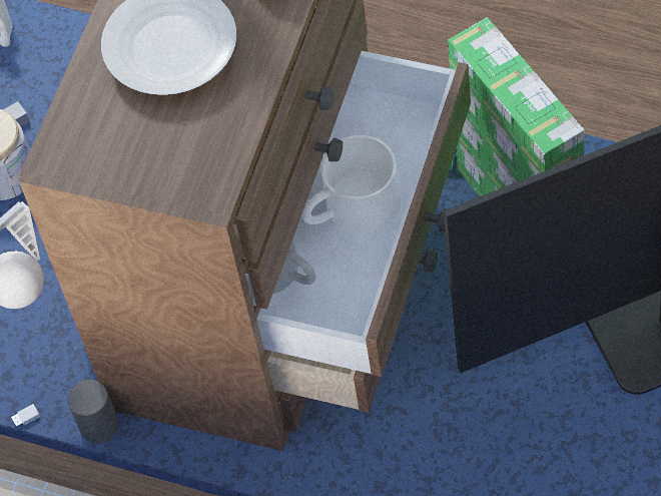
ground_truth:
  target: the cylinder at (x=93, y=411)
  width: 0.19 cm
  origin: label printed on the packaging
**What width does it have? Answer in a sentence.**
About 5 cm, going by the photo. Is 0.19 cm a typo?

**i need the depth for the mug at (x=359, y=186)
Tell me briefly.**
Approximately 258 cm.

